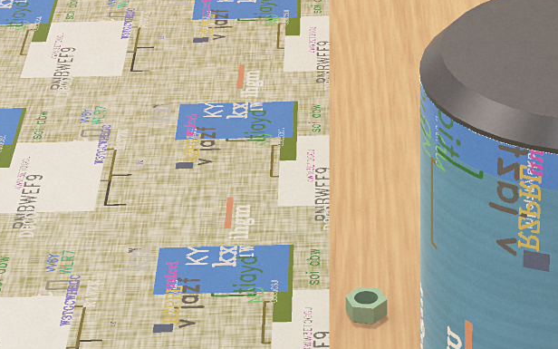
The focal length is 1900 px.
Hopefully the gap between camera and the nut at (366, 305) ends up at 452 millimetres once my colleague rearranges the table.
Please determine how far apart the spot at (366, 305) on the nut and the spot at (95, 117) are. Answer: 1892 millimetres
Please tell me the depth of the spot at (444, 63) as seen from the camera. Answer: 352 millimetres
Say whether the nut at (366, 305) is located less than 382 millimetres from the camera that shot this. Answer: nope
